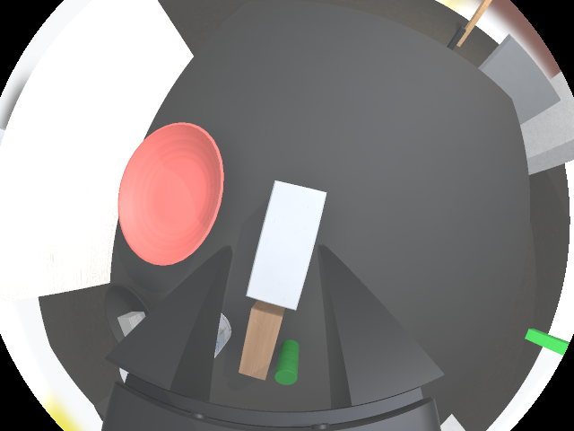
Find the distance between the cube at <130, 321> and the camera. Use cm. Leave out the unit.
17.3
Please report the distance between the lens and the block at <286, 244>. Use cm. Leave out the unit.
16.9
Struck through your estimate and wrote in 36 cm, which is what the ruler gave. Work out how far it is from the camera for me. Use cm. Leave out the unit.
36
